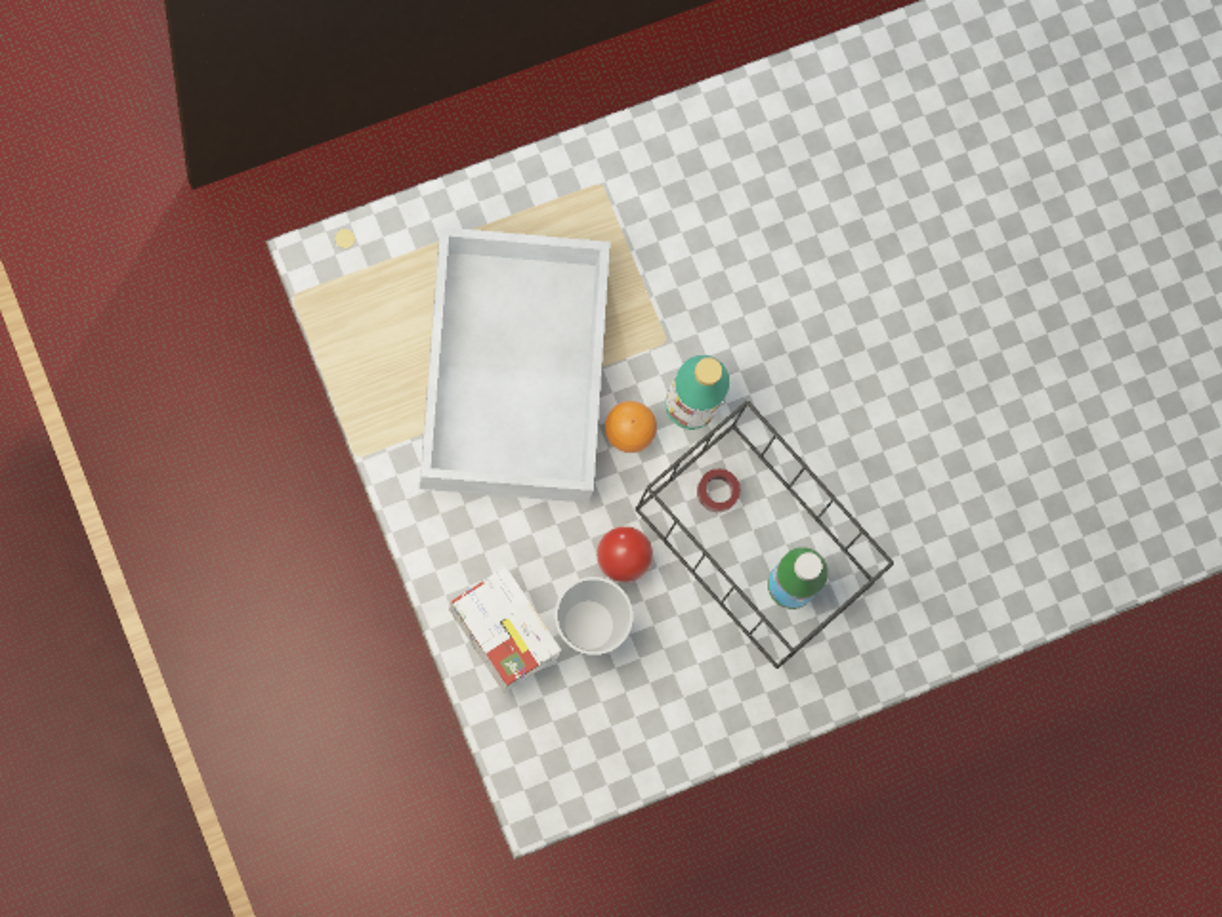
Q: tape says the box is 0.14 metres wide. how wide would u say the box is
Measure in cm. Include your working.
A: Actual size = 14.0 cm, as given
So the width is 14.0 cm.
